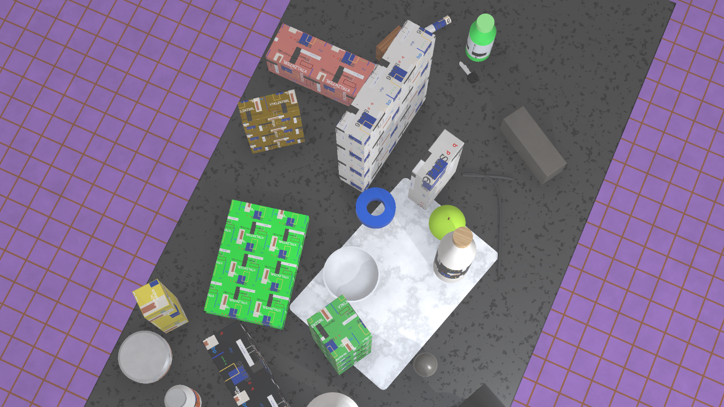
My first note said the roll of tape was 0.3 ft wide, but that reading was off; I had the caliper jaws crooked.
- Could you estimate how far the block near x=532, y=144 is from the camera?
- 6 ft or so.
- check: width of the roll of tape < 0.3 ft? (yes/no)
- Yes.
